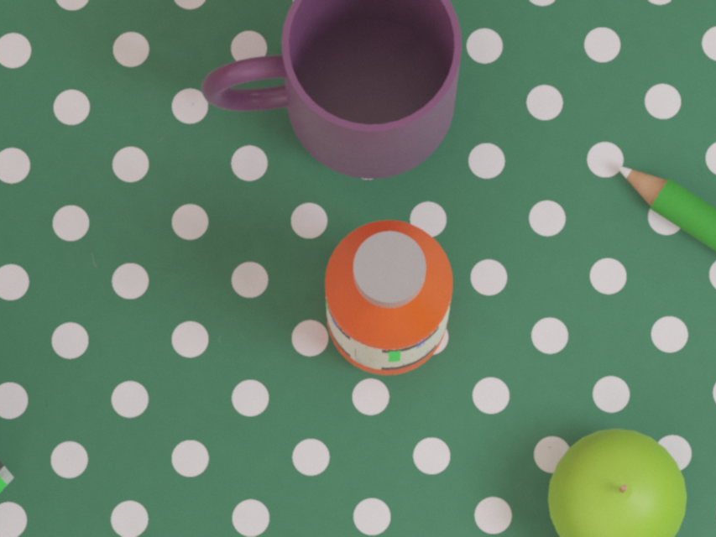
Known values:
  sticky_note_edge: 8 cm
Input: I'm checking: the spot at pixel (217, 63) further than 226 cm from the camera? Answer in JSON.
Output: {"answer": false}
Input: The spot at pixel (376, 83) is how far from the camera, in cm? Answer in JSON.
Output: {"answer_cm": 145}
